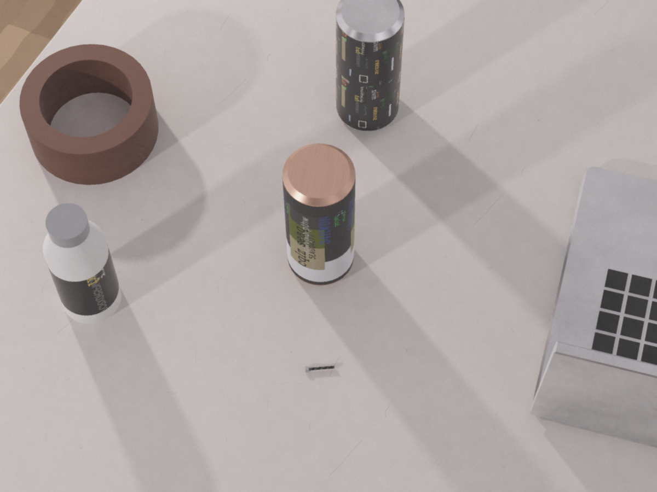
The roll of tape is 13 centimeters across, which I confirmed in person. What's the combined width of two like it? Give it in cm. 26 centimeters
